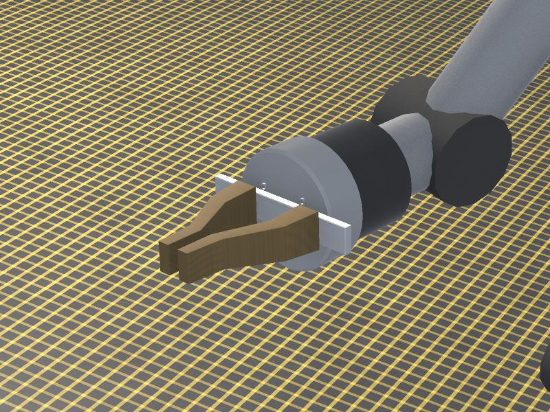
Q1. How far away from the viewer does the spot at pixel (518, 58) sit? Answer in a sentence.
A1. The spot at pixel (518, 58) sits about 1091 millimeters away.

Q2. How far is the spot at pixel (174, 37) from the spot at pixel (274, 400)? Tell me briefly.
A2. Looks like 873 millimeters.

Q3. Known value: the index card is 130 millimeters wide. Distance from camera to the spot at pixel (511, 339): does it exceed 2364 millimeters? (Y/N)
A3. N.

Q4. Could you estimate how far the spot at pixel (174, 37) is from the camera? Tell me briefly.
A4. Roughly 2218 millimeters.

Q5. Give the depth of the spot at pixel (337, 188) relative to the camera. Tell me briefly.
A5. 1028 millimeters, roughly.

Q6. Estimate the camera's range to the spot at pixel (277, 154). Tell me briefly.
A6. About 1038 millimeters.

